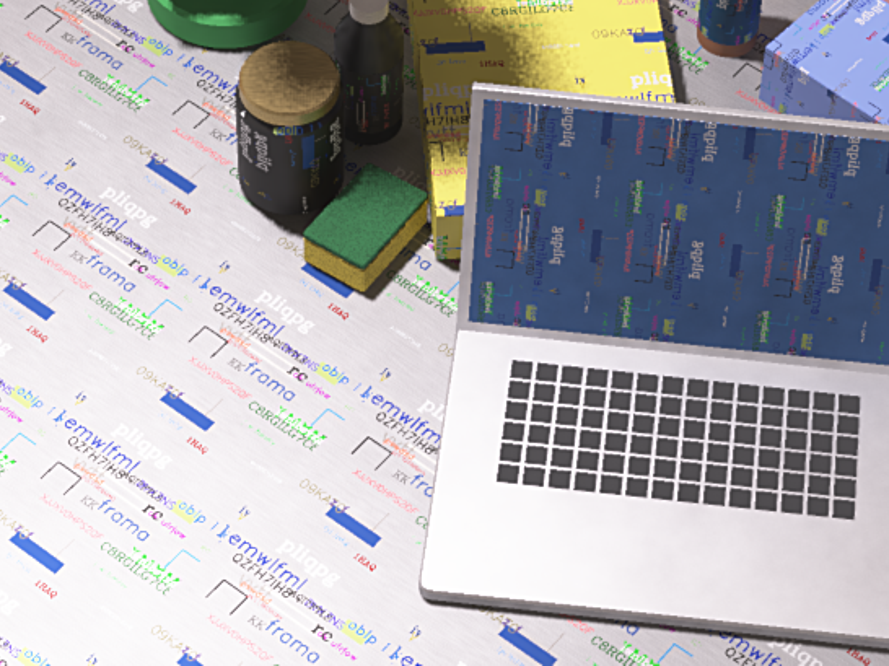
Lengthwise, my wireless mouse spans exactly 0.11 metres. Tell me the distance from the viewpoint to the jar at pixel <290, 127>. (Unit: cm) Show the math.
Actual size ≈ 13.8 cm
Edges: (287, 41), (292, 213)
Size in pixels = √((292 - 287)² + (213 - 41)²) = 172 px
Focal length ≈ 3400 px
Distance from the camera = focal length × actual size / size in pixels = 3400 × 13.8 / 172 = 272.8 cm
